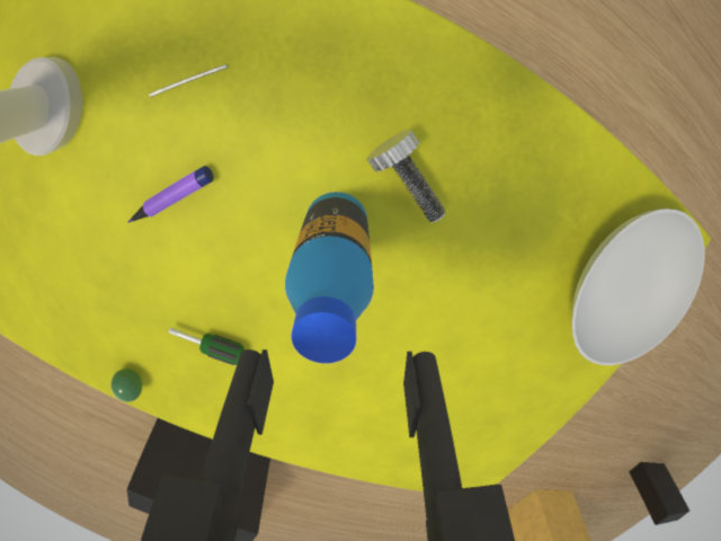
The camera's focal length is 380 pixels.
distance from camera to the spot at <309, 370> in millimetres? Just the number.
377
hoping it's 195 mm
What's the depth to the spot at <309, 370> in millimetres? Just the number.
377
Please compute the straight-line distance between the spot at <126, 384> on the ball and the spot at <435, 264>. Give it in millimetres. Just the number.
353
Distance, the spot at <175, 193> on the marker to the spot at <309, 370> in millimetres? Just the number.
217
